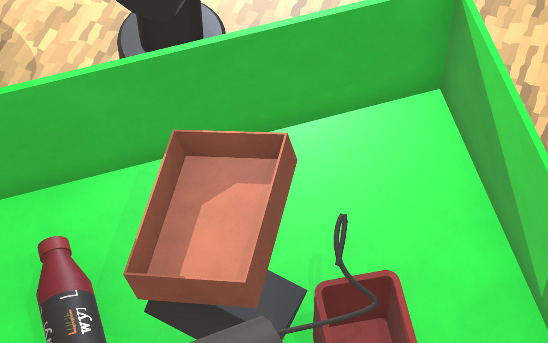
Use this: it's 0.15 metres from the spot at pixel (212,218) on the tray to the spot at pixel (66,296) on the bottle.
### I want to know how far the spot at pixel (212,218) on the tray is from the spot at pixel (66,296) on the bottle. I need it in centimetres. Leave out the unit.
15

